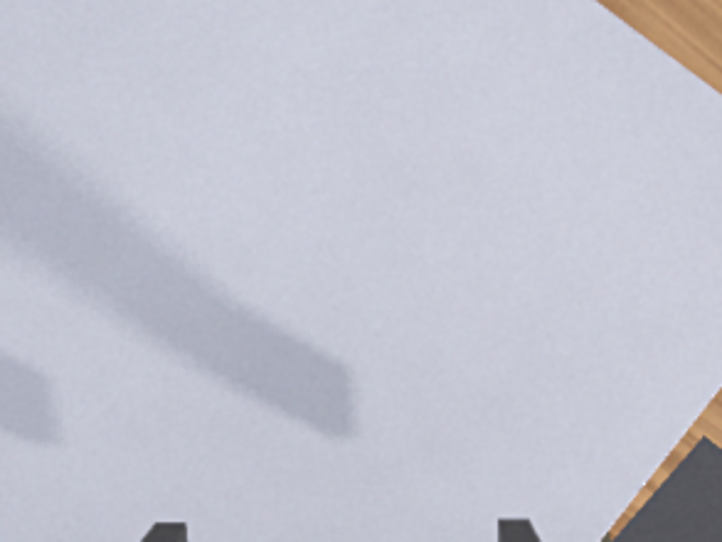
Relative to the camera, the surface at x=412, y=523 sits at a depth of 139 millimetres.
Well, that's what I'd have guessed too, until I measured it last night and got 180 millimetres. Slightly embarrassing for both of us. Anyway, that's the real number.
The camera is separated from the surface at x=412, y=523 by 180 millimetres.
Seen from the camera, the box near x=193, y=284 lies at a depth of 172 millimetres.
